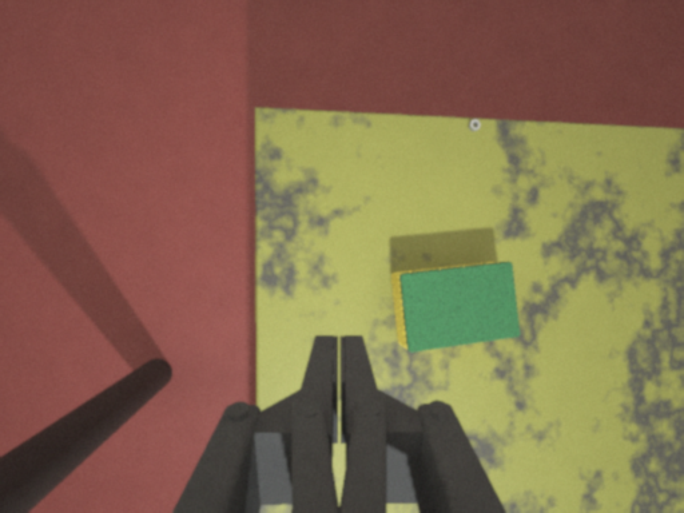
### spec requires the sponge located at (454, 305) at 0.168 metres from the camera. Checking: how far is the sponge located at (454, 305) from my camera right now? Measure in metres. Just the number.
0.299

